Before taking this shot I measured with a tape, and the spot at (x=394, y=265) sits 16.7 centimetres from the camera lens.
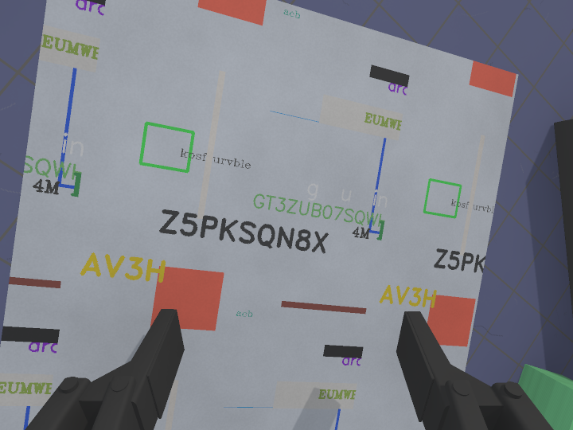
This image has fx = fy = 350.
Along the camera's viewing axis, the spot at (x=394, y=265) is 16.7 centimetres out.
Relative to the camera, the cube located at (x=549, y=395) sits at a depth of 17.5 centimetres.
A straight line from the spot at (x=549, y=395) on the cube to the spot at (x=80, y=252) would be 22.9 centimetres long.
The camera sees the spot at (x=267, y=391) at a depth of 15.6 centimetres.
